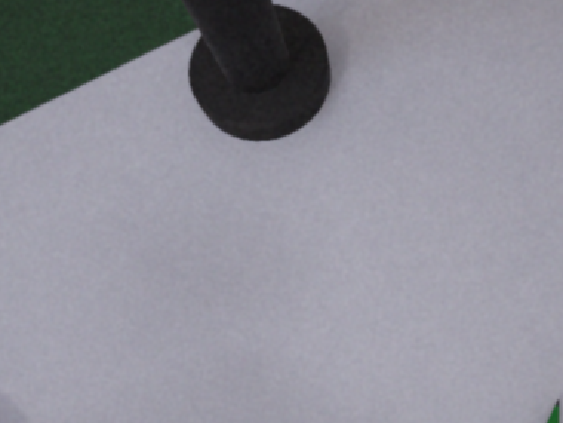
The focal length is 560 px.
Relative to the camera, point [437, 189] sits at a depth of 33.4 cm.
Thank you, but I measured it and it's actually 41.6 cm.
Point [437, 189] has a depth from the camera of 41.6 cm.
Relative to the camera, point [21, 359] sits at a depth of 44.1 cm.
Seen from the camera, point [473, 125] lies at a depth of 42.5 cm.
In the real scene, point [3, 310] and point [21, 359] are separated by 4.1 cm, point to point.
